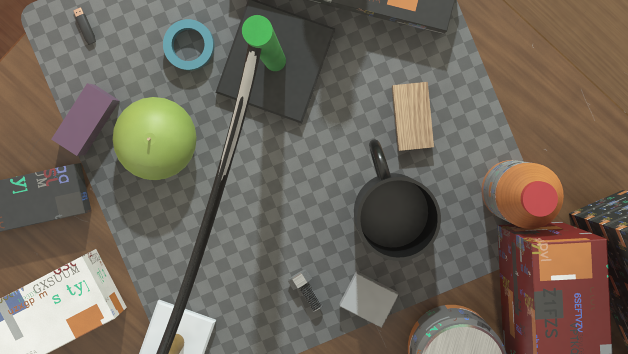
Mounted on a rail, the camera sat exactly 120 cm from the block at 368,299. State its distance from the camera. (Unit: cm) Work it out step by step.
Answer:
Distance from the camera = 120.0 cm (given)
Answer: 120.0 cm
